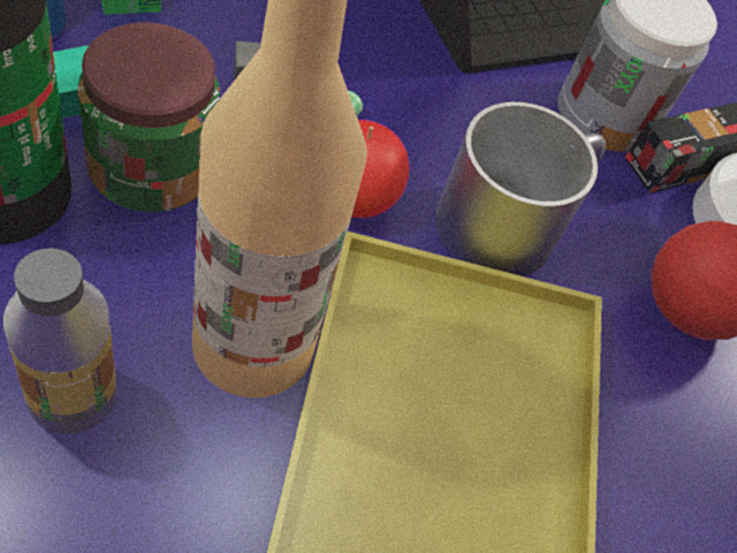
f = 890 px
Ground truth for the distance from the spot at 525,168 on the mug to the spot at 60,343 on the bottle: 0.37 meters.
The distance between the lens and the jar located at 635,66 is 0.65 meters.
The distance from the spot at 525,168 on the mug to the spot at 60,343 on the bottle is 0.37 meters.
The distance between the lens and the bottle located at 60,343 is 0.44 meters.
